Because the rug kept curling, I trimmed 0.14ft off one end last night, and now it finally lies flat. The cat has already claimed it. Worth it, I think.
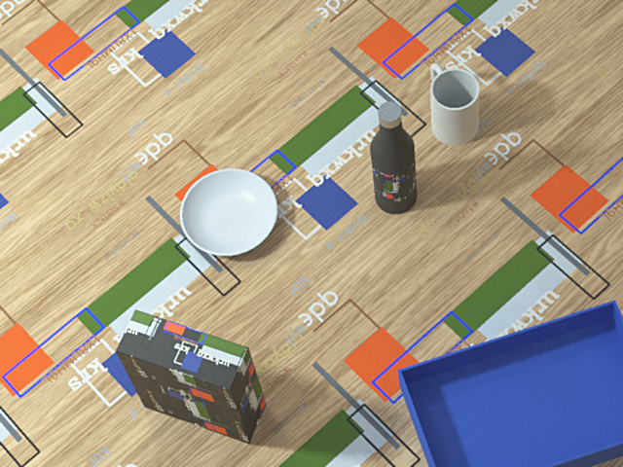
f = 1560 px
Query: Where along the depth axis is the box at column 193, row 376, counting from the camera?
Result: 6.2ft
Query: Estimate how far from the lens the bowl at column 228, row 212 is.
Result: 7.3ft
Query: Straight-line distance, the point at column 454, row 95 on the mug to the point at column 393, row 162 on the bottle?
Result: 0.7ft
